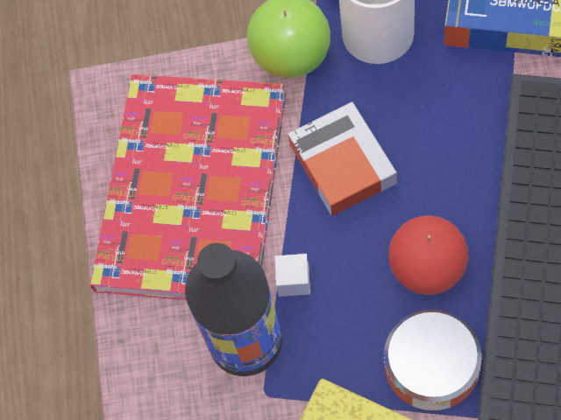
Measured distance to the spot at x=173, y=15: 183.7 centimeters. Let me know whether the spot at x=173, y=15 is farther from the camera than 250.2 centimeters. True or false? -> False.
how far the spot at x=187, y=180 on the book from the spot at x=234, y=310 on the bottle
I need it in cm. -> 17.8 centimeters.
